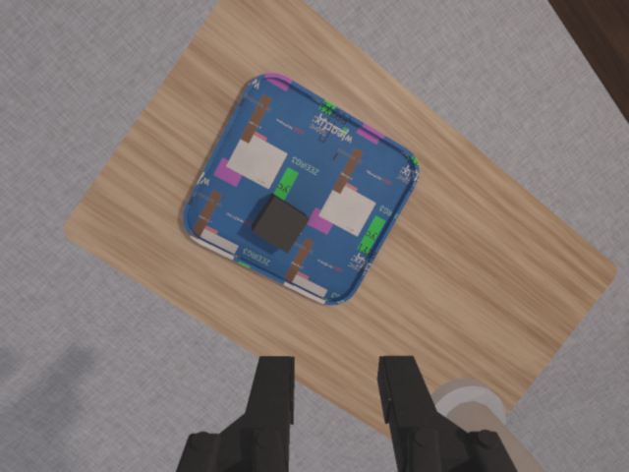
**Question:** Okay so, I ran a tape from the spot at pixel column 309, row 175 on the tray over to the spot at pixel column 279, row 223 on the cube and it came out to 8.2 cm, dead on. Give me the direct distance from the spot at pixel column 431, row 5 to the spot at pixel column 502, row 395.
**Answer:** Straight line: 54.2 cm.

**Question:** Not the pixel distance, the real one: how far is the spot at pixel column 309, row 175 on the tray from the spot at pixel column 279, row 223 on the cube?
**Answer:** Using the given value, 8.2 cm.

